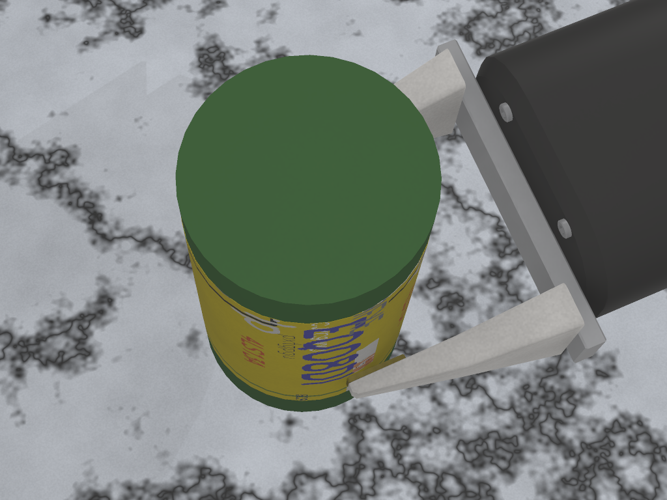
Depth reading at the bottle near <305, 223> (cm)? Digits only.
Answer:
28.7
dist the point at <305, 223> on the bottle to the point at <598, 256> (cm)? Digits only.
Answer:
9.5
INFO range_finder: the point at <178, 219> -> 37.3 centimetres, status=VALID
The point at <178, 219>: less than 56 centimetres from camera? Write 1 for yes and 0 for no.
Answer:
1
